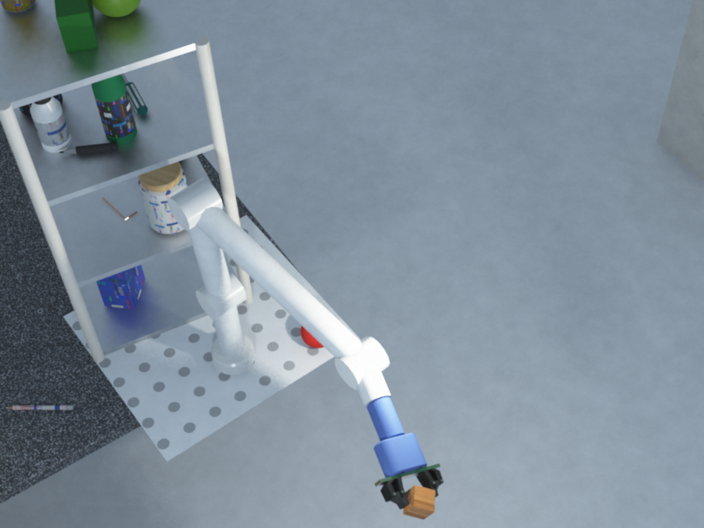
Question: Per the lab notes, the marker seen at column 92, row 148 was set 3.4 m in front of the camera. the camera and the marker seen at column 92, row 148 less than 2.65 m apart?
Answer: No.

